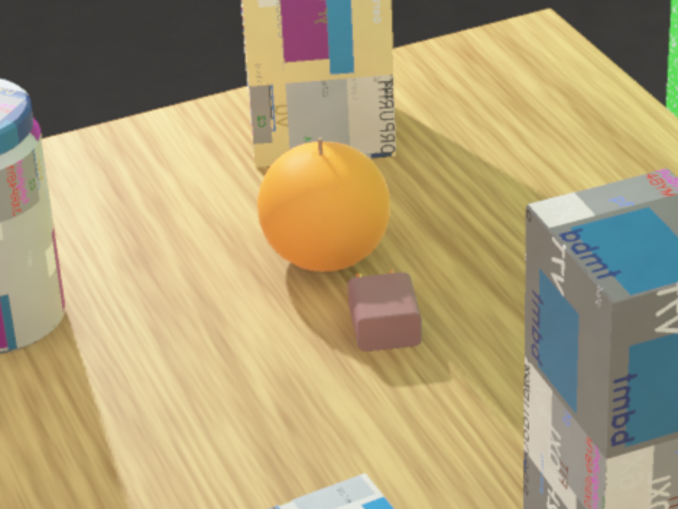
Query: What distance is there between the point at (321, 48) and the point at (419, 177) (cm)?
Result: 10
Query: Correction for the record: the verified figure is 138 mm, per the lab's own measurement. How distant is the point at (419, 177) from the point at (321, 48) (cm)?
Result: 13.8
